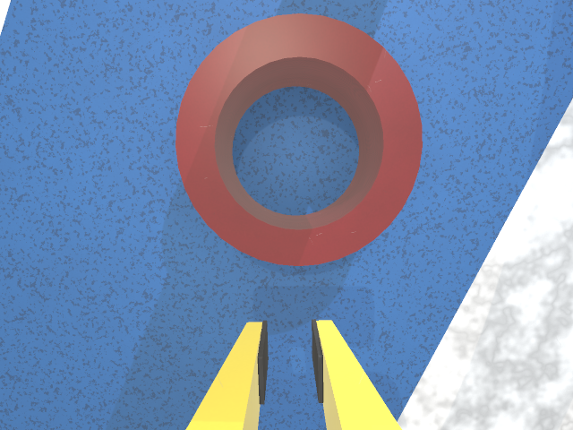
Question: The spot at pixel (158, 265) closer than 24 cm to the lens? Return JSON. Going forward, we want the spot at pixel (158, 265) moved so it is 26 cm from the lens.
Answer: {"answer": true}

